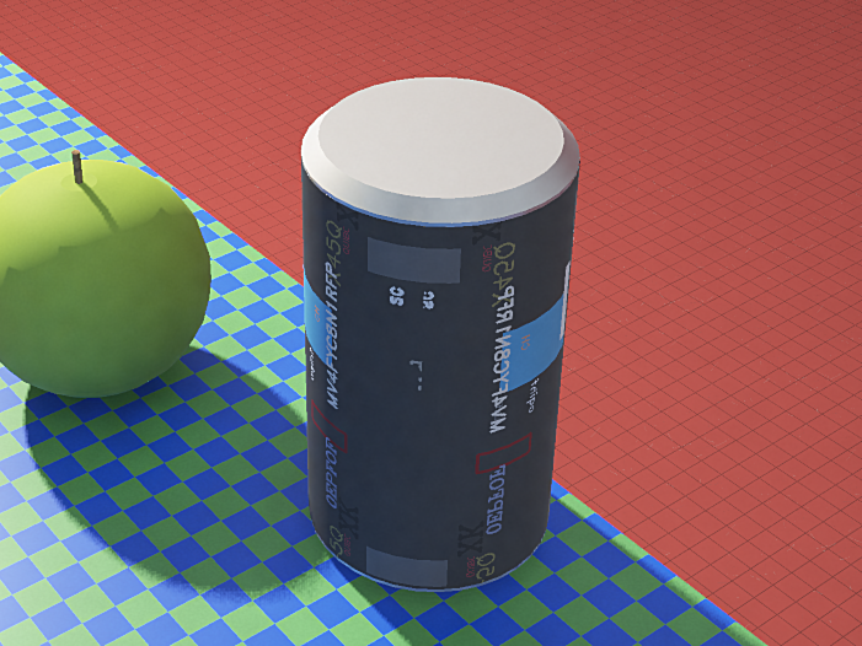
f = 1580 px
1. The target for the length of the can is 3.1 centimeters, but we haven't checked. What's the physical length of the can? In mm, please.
Roughly 132 mm.
